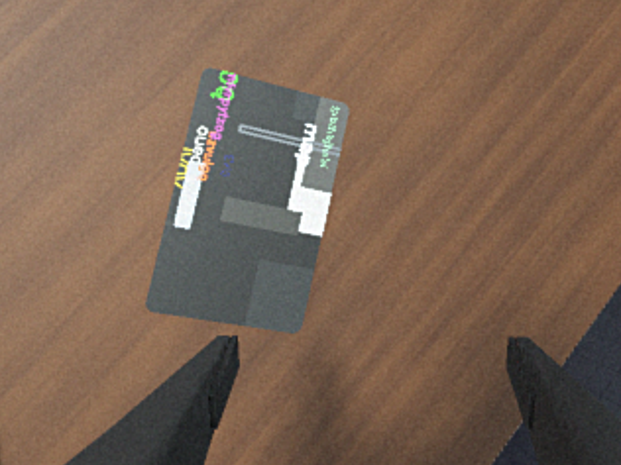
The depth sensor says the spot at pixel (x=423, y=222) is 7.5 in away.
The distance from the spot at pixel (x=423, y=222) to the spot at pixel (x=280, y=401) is 2.6 in.
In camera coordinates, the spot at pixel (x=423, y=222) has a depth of 7.5 in.
